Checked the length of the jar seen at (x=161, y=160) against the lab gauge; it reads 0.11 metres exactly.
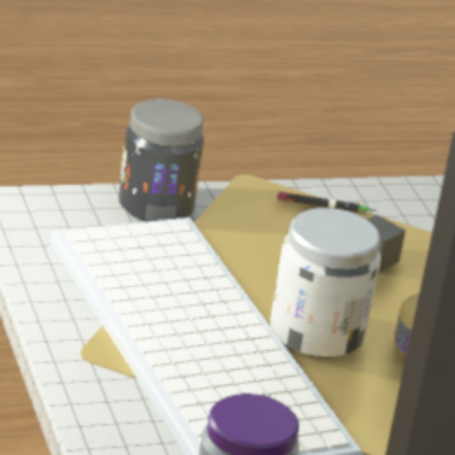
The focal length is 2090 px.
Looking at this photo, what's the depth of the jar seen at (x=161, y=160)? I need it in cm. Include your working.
Actual size = 11.0 cm (given)
Opposite edges: (155, 220), (169, 100)
Size in the image = √((169 − 155)² + (220 − 100)²) = 121 px
Depth = focal length × actual size ÷ size in the image = 2090 × 11.0 ÷ 121 = 190.0 cm
